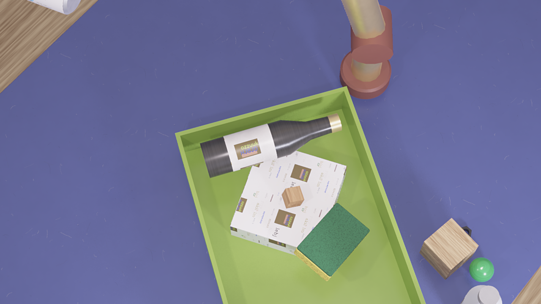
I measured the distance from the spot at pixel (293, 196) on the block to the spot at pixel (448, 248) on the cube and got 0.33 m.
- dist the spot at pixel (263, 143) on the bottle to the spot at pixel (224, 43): 0.35 m
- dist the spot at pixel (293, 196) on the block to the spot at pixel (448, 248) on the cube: 0.33 m
